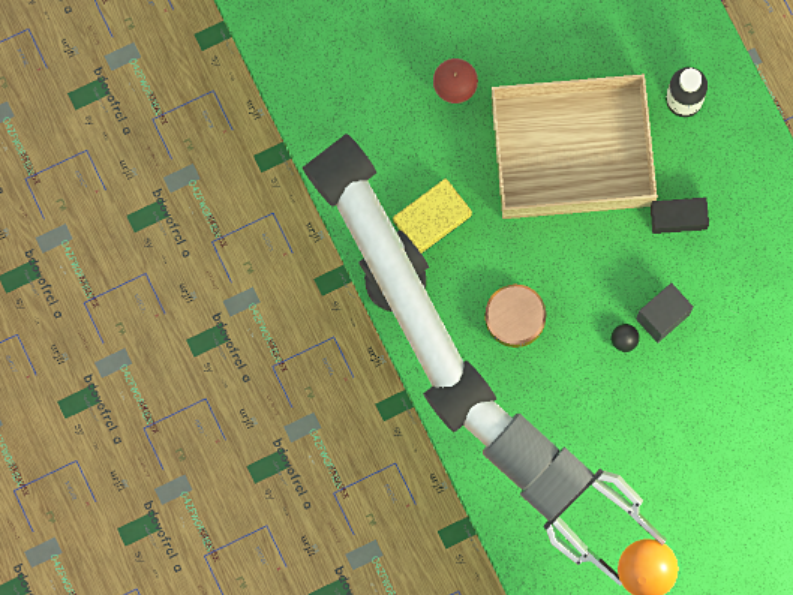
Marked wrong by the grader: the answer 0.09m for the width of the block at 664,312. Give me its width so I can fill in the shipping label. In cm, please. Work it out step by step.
Distance ≈ 359.8 cm
Opposite edges: (646, 328), (683, 296)
Span in the image = √((683 − 646)² + (328 − 296)²) = 49 px
Focal length ≈ 2610 px
True span = distance × span in the image / focal length = 359.8 × 49 / 2610 = 6.8 cm
